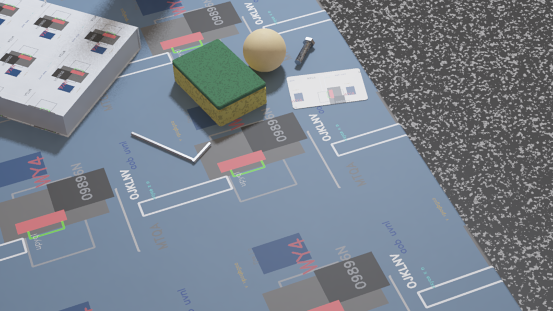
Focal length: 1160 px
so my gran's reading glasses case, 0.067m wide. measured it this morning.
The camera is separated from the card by 1.3m.
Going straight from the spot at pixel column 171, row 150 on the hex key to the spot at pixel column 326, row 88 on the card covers 0.2m.
